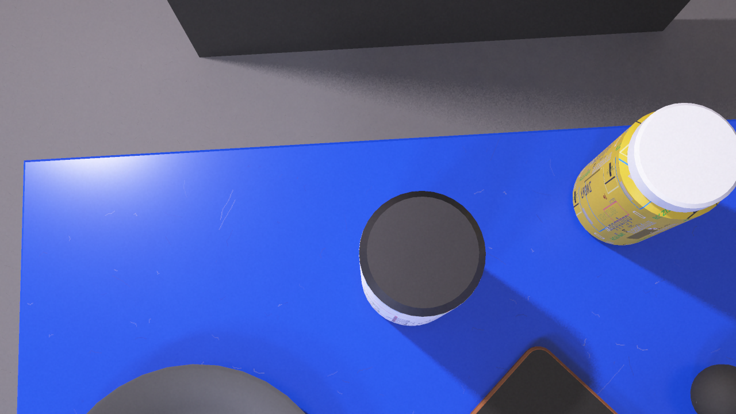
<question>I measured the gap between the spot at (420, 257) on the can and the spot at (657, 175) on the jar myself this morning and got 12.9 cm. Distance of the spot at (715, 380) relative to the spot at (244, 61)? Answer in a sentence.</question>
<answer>From the spot at (244, 61) to the spot at (715, 380) it is 90.3 cm.</answer>
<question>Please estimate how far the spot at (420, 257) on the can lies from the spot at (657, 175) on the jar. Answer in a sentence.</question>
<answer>The distance from the spot at (420, 257) on the can to the spot at (657, 175) on the jar is 12.9 cm.</answer>
